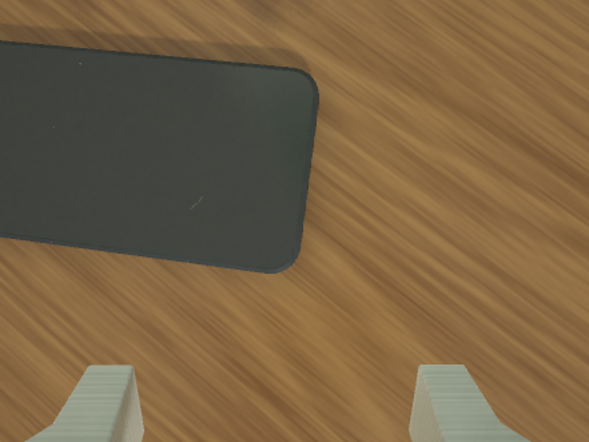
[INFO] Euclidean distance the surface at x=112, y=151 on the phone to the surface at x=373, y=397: 13 cm
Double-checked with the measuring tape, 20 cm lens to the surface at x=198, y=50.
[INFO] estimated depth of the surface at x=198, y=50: 20 cm
